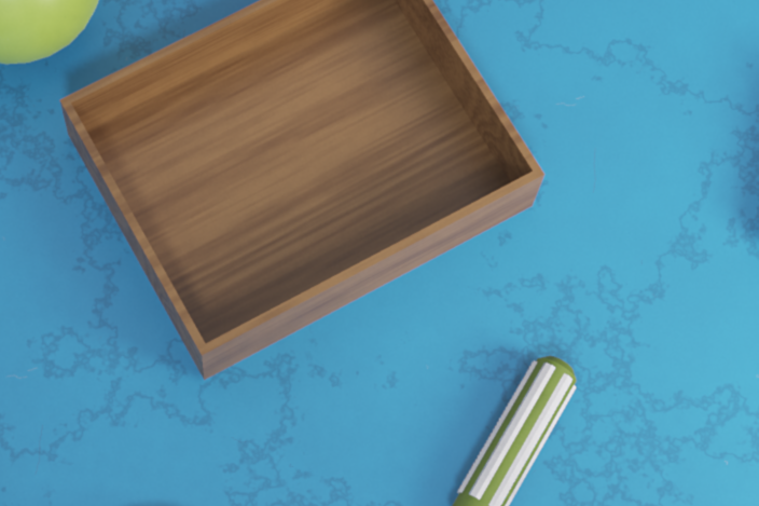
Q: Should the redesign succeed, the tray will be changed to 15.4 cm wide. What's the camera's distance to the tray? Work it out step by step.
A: True span ≈ 15.1 cm
Edge pixels: (127, 242), (470, 60)
Apparent span = sqrt((470 - 127)^2 + (242 - 60)^2) = 388 px
Focal length ≈ 1920 px
Depth = focal length * true span / apparent span = 1920 * 15.1 / 388 = 74.7 cm
